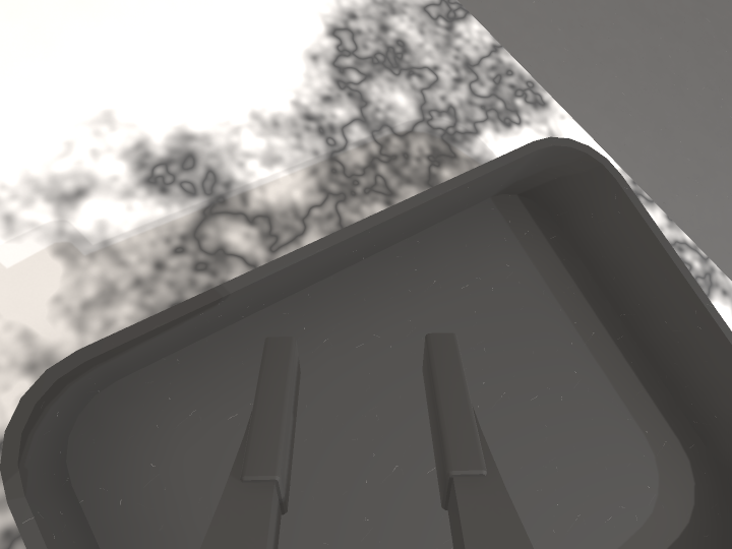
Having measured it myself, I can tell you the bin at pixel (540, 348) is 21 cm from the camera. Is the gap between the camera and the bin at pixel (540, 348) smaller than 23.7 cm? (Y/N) Y
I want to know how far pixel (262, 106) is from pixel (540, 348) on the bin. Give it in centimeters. around 15 cm
